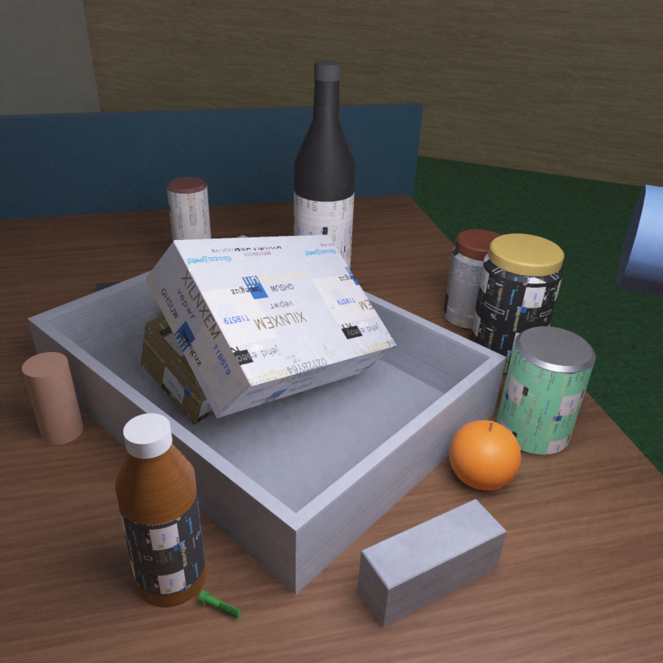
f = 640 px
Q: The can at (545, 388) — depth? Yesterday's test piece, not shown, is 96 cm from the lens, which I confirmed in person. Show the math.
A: Actual span ≈ 7.1 cm
Edges: (506, 378), (581, 402)
Apparent span = √((581 − 506)² + (402 − 378)²) = 79 px
Distance = focal length × actual span ÷ apparent span = 640 × 7.1 ÷ 79 = 57.5 cm
